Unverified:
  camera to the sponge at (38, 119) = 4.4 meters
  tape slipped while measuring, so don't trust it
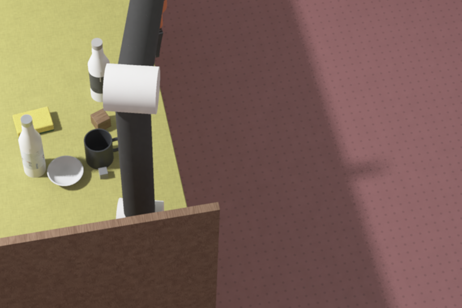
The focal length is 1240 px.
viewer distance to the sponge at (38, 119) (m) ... 3.4
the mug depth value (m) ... 3.4
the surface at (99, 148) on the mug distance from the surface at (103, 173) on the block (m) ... 0.1
